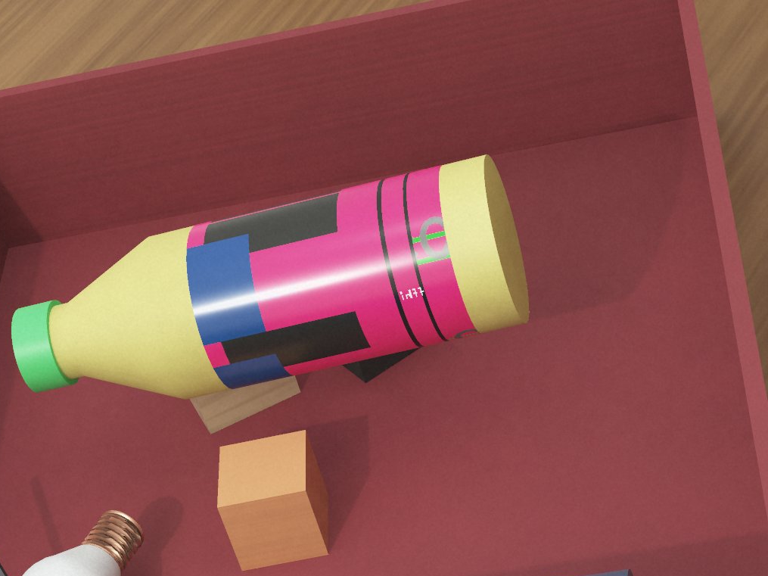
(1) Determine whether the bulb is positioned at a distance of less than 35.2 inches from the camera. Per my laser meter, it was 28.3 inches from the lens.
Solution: Yes.
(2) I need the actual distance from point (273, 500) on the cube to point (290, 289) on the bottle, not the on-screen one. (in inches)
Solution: 2.7 inches.
